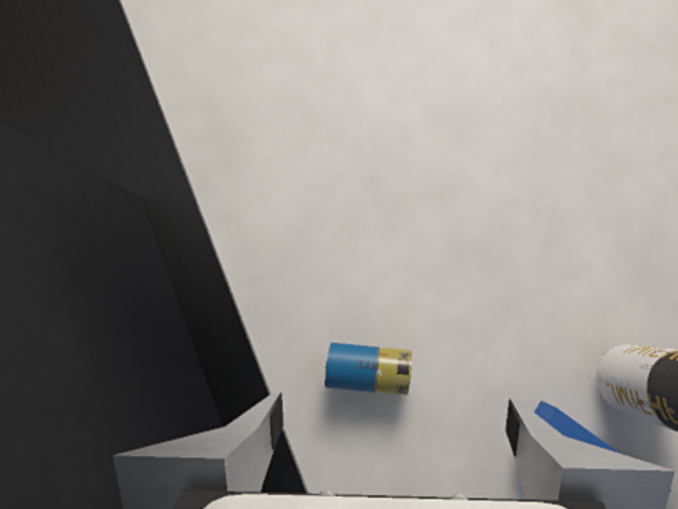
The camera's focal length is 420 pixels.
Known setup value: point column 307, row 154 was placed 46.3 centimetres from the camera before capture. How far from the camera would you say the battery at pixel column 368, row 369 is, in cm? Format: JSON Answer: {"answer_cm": 38.1}
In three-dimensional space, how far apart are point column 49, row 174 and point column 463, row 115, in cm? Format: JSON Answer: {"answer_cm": 94.1}
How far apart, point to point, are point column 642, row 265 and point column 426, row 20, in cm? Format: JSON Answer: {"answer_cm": 37.1}
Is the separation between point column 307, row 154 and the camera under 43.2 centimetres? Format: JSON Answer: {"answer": false}
